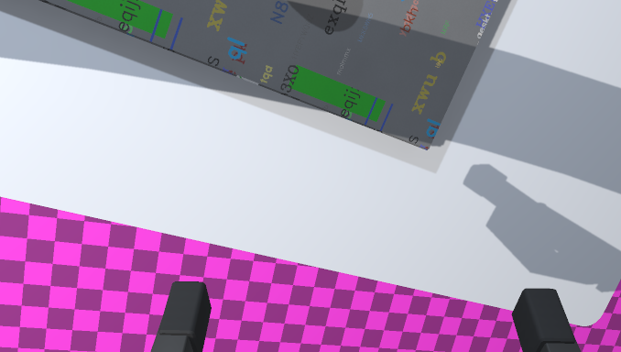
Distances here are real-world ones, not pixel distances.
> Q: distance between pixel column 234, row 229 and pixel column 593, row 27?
23.8 cm
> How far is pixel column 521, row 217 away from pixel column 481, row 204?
3.1 cm
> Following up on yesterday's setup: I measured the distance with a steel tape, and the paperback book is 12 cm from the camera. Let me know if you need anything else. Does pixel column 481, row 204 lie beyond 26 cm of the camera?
yes
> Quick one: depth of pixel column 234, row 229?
28.3 cm
